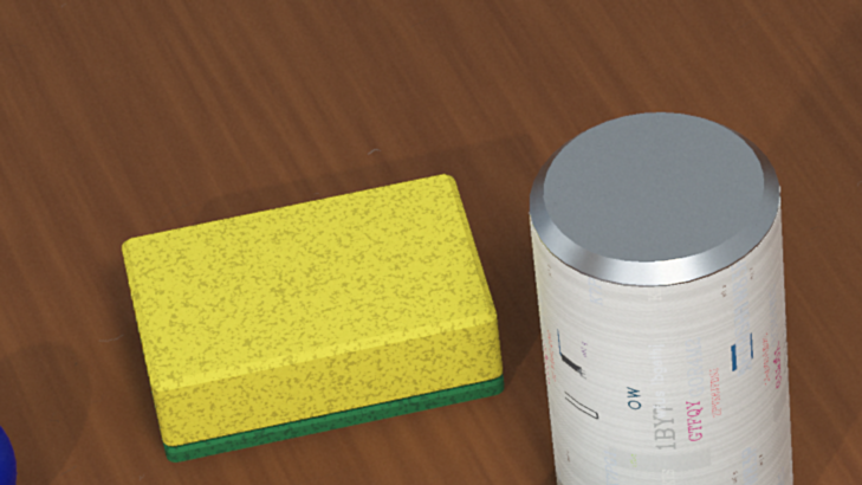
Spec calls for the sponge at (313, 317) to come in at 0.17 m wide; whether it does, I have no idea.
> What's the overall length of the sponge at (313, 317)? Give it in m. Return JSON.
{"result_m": 0.101}
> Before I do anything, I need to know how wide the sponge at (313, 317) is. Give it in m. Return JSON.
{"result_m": 0.07}
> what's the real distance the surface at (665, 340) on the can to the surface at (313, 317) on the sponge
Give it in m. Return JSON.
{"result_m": 0.147}
